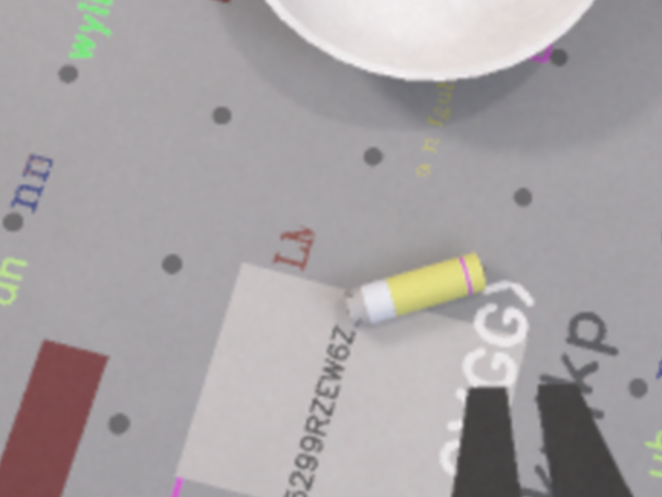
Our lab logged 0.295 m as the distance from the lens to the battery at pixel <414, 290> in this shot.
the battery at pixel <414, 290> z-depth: 0.295 m.
